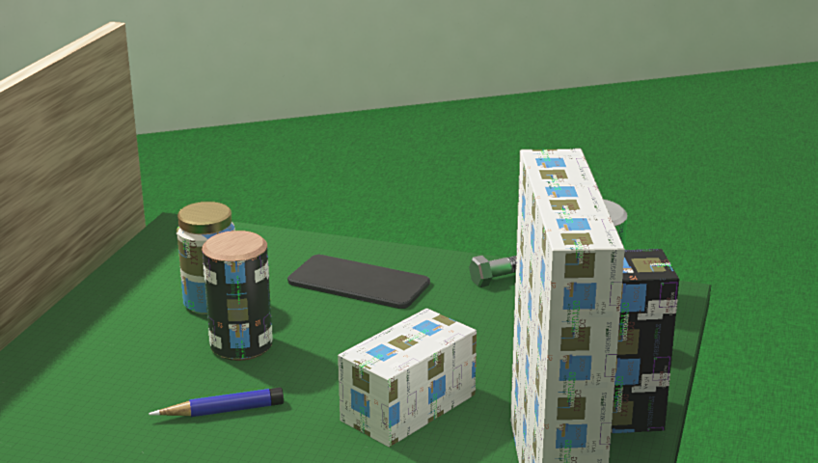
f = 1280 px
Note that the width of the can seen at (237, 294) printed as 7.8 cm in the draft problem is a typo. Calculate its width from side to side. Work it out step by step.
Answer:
Distance from the camera: about 131.4 cm
Opposite edges: (207, 297), (269, 293)
Apparent size = sqrt((269 - 207)^2 + (297 - 293)^2) = 62 px
Real size = distance from the camera * apparent size / focal length = 131.4 * 62 / 1280 = 6.4 cm
